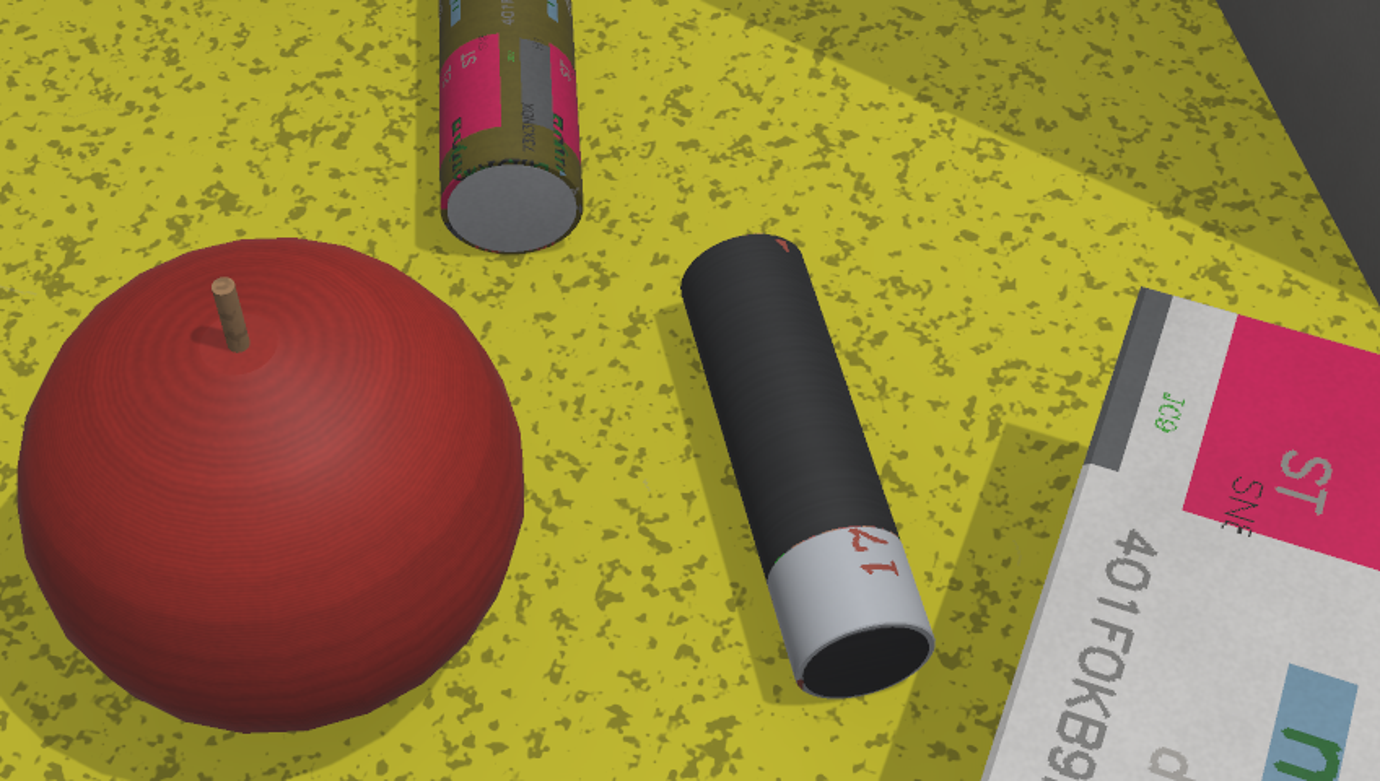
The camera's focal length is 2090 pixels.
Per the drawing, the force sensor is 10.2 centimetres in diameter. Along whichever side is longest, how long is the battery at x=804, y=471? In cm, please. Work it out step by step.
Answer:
Depth ≈ 27.9 cm
Edge pixels: (725, 241), (875, 691)
Size in pixels = √((875 − 725)² + (691 − 241)²) = 474 px
True size = depth × size in pixels ÷ focal length = 27.9 × 474 ÷ 2090 = 6.3 cm
